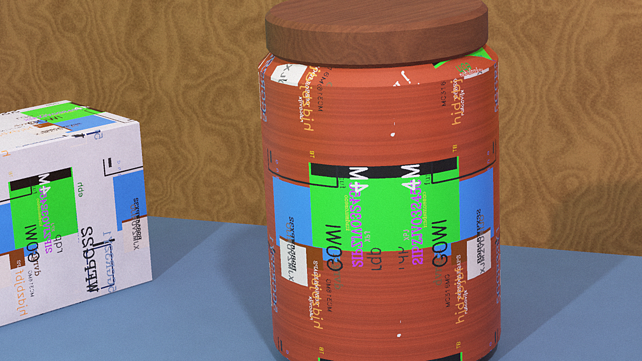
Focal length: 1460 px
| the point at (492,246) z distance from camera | 53.1 cm. |
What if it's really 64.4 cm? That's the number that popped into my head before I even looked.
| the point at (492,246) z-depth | 53.1 cm. |
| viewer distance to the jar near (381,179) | 49.9 cm. |
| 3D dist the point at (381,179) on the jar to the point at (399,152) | 1.1 cm. |
